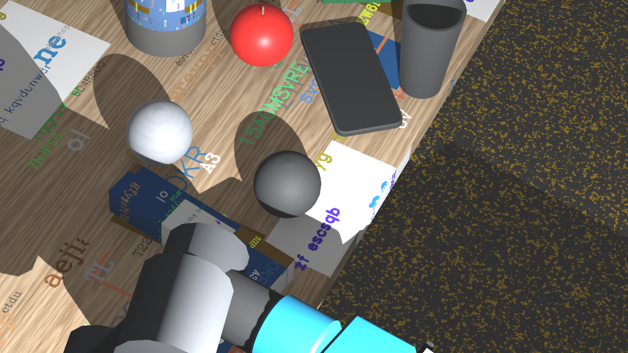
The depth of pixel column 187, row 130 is 1.45 m.
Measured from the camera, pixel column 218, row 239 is 1.15 m away.
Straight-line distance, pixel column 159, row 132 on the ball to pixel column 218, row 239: 0.31 m.
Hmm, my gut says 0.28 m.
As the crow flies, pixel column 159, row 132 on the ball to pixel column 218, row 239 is 0.31 m.
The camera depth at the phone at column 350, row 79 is 1.56 m.
